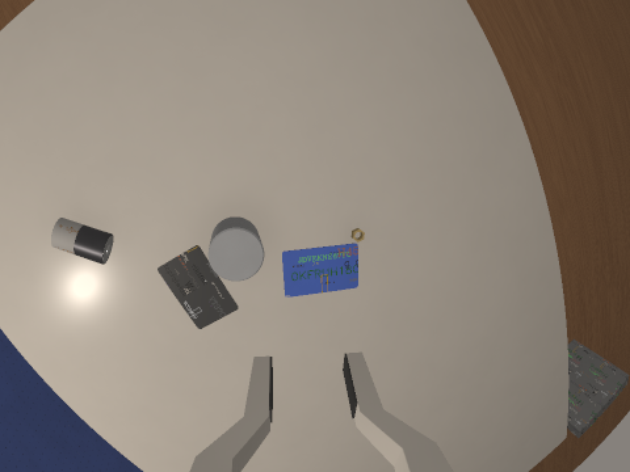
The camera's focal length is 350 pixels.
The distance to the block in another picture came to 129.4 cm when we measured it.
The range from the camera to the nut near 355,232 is 38.2 cm.
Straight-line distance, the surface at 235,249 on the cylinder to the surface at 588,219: 211.4 cm.
